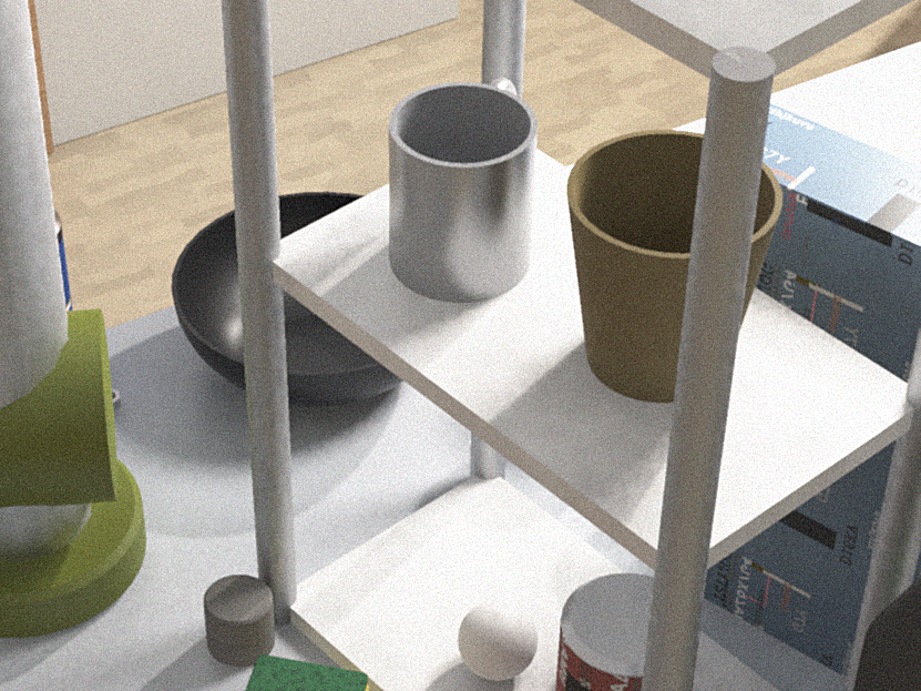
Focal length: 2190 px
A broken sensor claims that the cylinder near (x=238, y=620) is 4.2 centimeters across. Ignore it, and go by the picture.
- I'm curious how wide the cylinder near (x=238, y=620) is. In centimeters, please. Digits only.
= 3.6
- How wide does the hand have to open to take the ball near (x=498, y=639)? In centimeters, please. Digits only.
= 4.2
